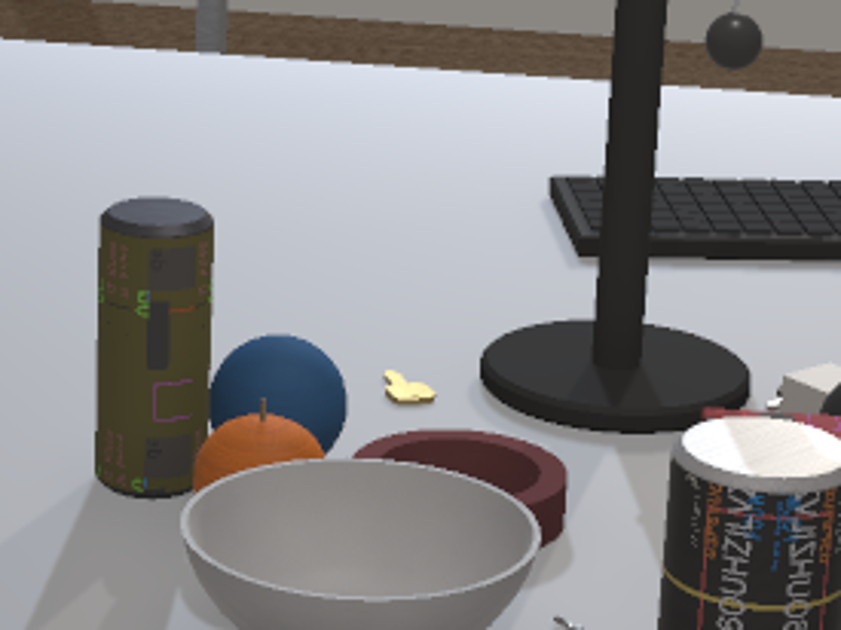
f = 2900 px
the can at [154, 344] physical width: 0.05 meters
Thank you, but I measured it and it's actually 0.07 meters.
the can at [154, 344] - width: 0.07 meters
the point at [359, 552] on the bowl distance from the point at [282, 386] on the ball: 0.16 meters
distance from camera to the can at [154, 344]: 1.84 meters
